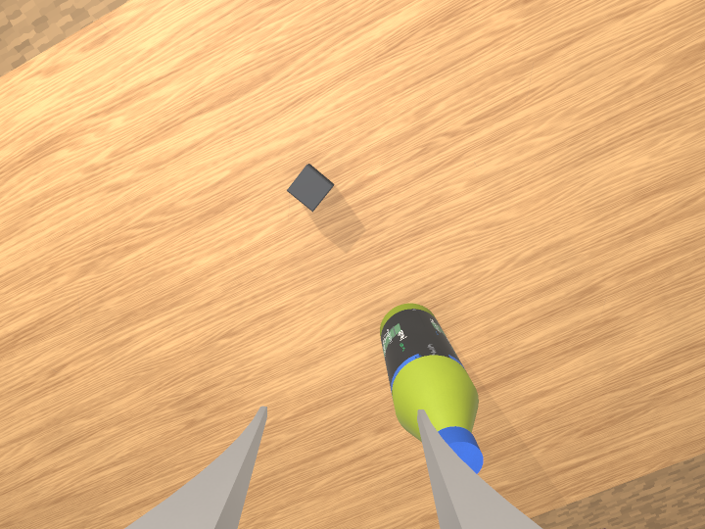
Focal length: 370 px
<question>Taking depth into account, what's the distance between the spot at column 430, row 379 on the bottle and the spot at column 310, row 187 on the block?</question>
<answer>7.2 in.</answer>
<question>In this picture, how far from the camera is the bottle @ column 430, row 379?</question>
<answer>10.2 in.</answer>
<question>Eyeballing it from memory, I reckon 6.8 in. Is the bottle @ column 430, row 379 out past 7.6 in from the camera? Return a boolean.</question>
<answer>True</answer>
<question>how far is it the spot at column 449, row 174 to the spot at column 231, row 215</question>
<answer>8.3 in.</answer>
